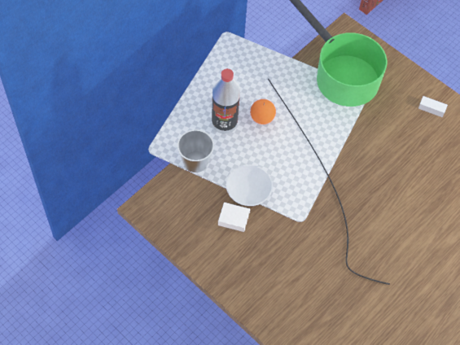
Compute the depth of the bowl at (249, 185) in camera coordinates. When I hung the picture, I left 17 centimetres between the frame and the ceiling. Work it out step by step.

Actual span ≈ 11.1 cm
Endpoints: (226, 185), (272, 185)
Apparent span = 272 − 226 = 46 px
Focal length ≈ 870 px
Distance from the camera = focal length × actual span / apparent span = 870 × 11.1 / 46 = 209.9 cm
